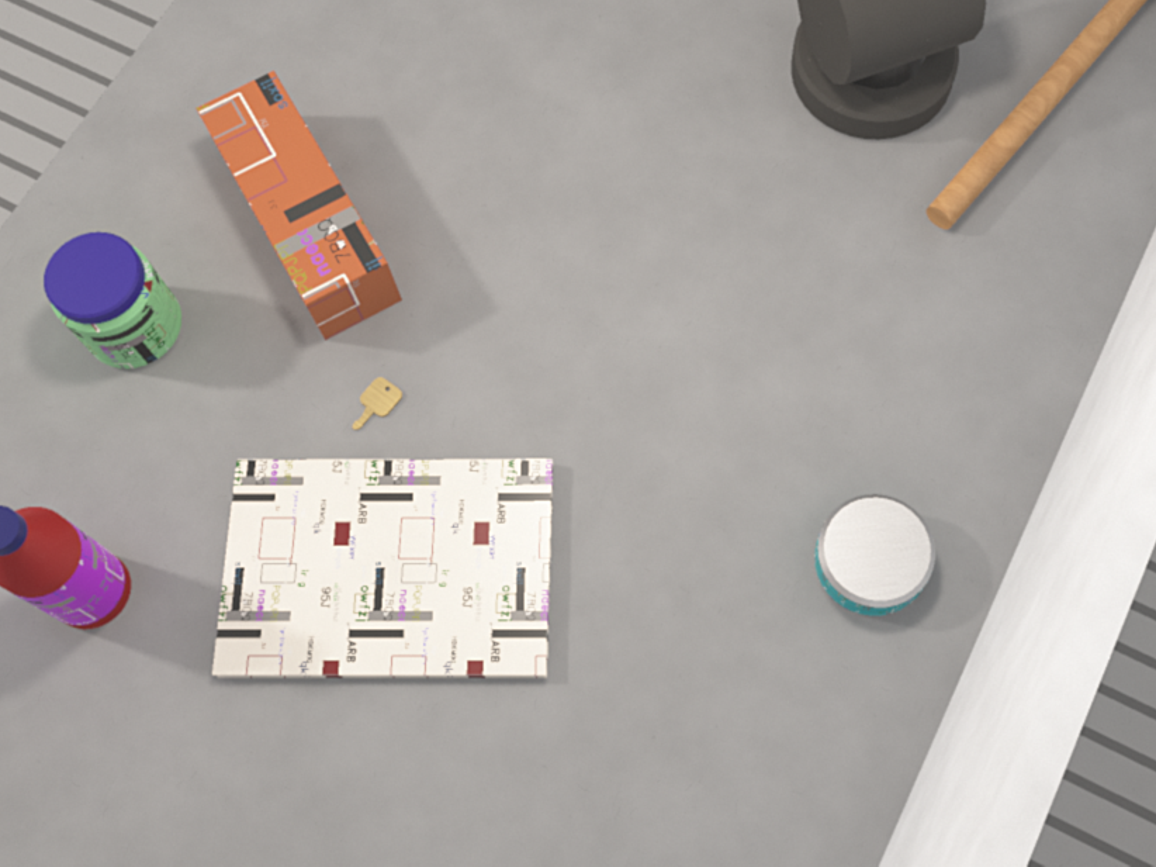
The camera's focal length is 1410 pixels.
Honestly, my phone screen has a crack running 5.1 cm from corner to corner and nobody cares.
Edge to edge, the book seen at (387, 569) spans 16.5 cm.
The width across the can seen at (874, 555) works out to 8.3 cm.
